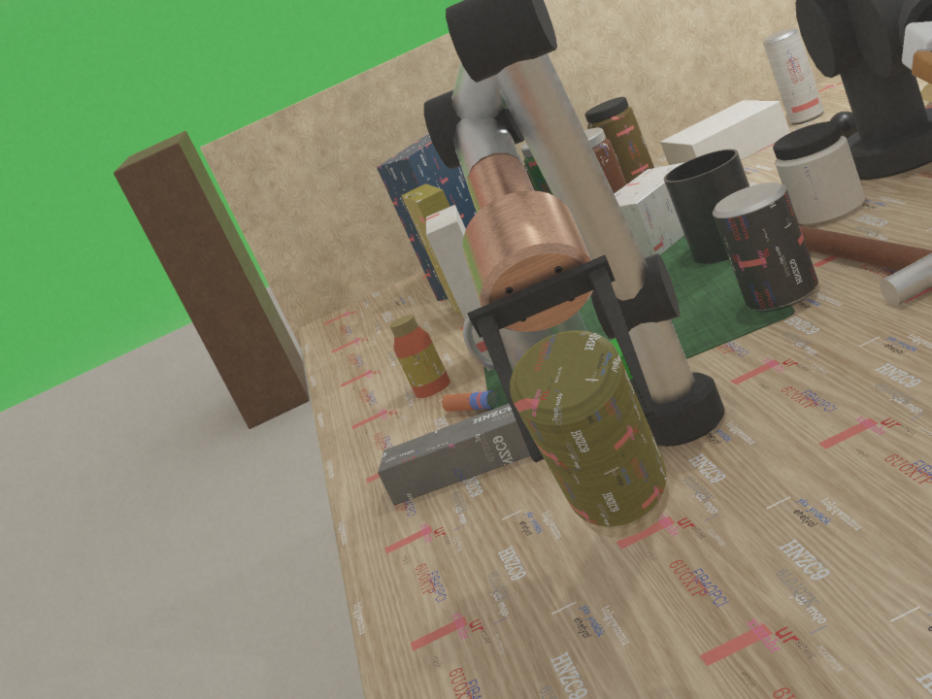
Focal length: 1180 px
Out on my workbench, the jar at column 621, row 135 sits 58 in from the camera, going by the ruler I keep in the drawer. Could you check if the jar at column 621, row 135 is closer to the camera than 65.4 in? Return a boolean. true
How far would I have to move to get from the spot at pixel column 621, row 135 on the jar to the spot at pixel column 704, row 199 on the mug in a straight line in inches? 15.4 in
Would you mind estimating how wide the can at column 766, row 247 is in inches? 2.3 in
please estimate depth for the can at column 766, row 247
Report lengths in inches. 37 in
